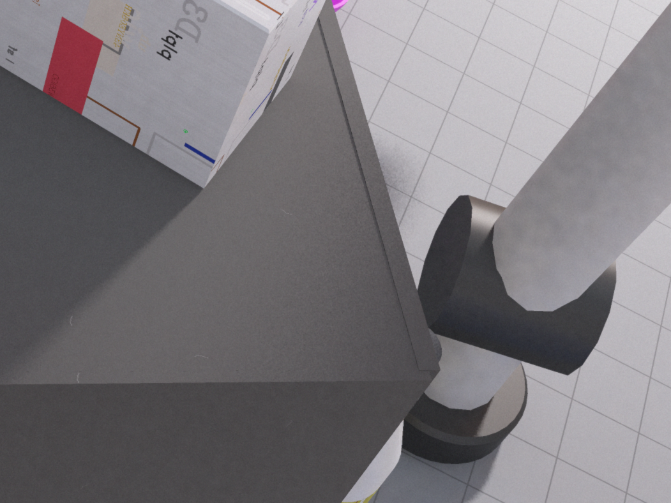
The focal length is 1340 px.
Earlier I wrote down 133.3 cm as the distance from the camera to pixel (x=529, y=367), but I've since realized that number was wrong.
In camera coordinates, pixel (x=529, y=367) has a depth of 100.9 cm.
